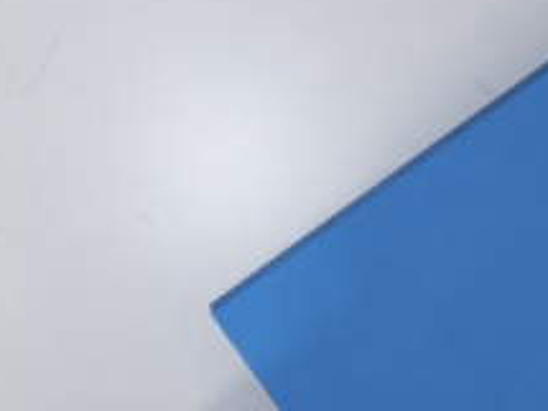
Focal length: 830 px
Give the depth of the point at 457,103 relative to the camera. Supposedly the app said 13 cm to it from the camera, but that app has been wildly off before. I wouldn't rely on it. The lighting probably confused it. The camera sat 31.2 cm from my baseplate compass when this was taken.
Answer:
That's 11.8 cm.
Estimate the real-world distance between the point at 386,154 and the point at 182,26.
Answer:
roughly 3.3 cm
